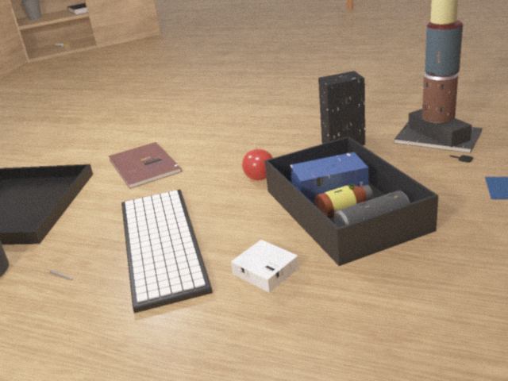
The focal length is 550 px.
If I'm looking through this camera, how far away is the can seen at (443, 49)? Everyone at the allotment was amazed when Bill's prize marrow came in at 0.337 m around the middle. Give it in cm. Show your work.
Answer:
Actual size ≈ 7.2 cm
Endpoints: (425, 47), (460, 49)
Size in pixels = √((460 - 425)² + (49 - 47)²) = 35 px
Depth = focal length · actual size / size in pixels = 550 · 7.2 / 35 = 113.1 cm
